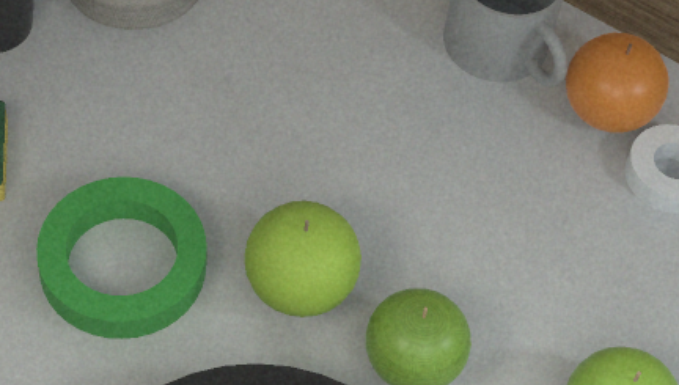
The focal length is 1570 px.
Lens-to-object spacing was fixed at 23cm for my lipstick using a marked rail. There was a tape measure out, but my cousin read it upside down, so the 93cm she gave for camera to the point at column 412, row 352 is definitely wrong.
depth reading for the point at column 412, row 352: 99.9cm
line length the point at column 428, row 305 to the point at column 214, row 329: 15.1cm
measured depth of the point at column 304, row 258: 101.7cm
